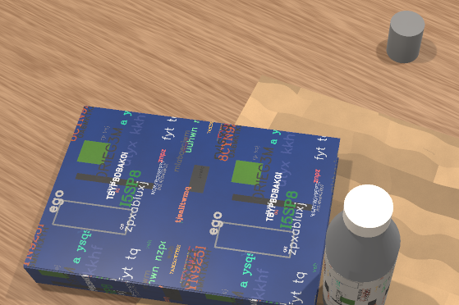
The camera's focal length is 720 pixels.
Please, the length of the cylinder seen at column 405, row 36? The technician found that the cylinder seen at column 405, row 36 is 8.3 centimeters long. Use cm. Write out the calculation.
Actual span = 8.3 cm (from the question)
No estimate is needed, so the answer is 8.3 cm.
